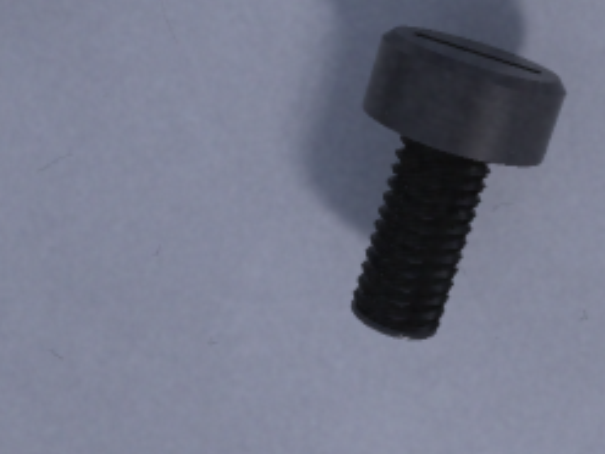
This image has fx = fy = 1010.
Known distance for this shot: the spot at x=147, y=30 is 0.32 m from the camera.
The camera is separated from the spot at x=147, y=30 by 0.32 m.
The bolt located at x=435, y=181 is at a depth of 0.27 m.
